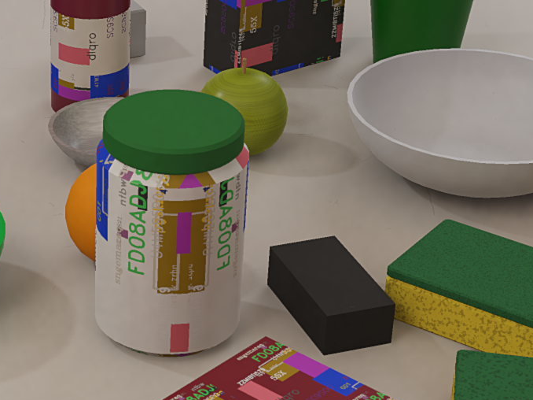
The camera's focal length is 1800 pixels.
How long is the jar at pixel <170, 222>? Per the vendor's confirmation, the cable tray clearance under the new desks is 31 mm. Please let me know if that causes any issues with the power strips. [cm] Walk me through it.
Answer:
Distance from the camera ≈ 97.0 cm
Endpoints: (164, 356), (175, 90)
Size in pixels = √((175 - 164)² + (356 - 90)²) = 266 px
Actual size = distance from the camera × size in pixels / focal length = 97.0 × 266 / 1800 = 14.3 cm
